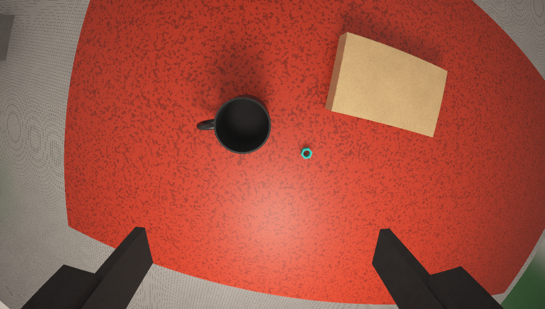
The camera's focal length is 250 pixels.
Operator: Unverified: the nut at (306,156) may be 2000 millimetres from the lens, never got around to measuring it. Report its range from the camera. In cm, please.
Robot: The nut at (306,156) is at a depth of 46.9 centimetres.
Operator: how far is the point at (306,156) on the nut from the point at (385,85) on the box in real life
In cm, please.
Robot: A string stretched from the point at (385,85) on the box to the point at (306,156) on the nut would measure 20 centimetres.
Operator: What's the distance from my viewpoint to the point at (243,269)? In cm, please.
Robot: In camera coordinates, the point at (243,269) has a depth of 54.8 centimetres.
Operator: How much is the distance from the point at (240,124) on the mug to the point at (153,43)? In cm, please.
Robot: The straight-line distance between the point at (240,124) on the mug and the point at (153,43) is 23.3 centimetres.
